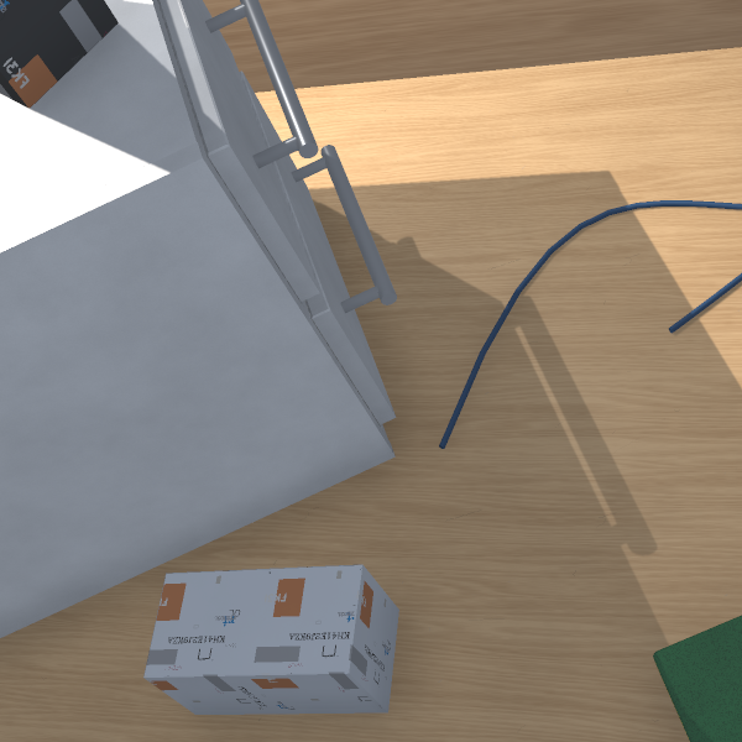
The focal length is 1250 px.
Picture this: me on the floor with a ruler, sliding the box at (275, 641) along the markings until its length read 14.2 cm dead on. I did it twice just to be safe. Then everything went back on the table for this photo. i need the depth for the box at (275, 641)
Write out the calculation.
Physical size = 14.2 cm (from the question)
Endpoints: (151, 641), (394, 638)
Size in pixels = sqrt((394 - 151)^2 + (641 - 638)^2) = 243 px
Distance = focal length * physical size / size in pixels = 1250 * 14.2 / 243 = 73.0 cm
